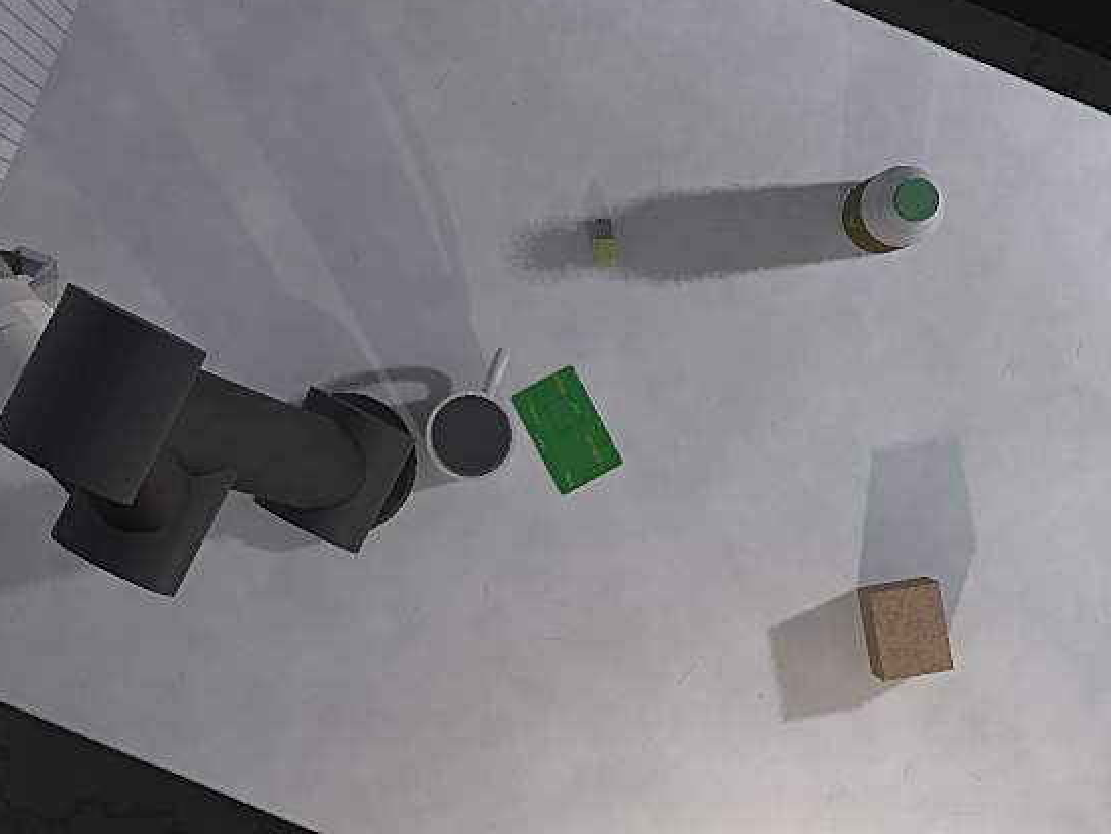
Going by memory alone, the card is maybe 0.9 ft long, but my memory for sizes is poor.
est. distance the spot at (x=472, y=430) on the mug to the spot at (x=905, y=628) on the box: 1.2 ft
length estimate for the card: 0.3 ft
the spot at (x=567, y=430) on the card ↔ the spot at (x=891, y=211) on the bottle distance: 1 ft
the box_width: 0.2 ft
